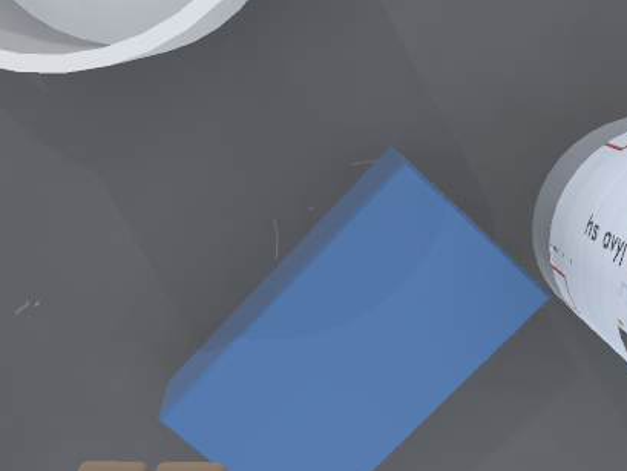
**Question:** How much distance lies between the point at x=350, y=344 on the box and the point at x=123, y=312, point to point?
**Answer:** about 6.6 centimetres

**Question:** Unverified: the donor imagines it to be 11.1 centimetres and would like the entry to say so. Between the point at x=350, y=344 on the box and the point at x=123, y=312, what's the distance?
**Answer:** about 6.6 centimetres

